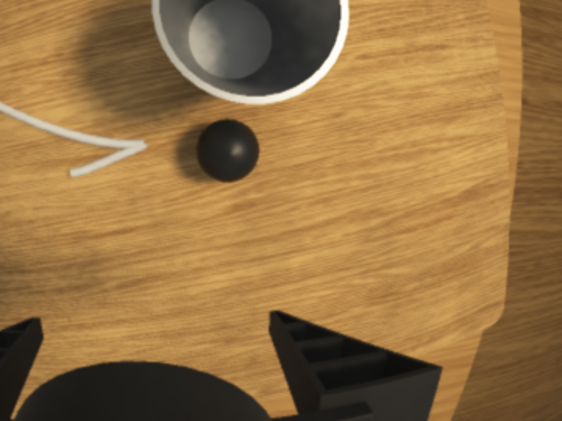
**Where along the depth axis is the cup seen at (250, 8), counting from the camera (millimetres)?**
255

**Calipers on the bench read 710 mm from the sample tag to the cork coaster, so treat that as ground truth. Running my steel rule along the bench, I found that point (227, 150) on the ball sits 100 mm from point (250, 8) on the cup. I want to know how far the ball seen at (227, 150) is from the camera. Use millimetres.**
240

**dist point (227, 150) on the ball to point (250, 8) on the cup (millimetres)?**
100

